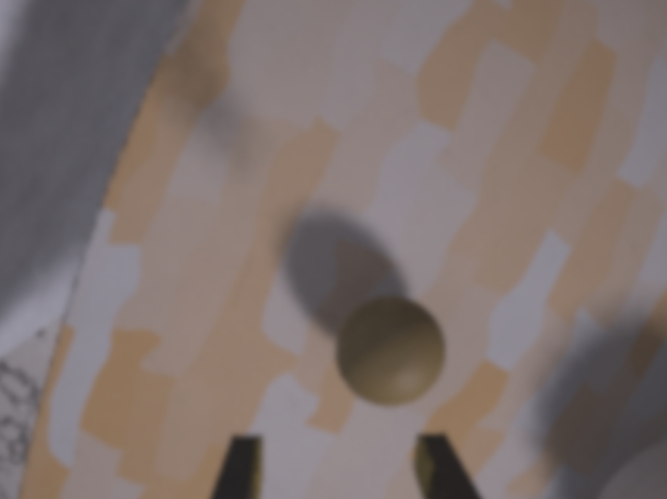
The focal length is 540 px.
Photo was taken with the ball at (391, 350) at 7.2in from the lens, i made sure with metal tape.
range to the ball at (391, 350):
7.2in
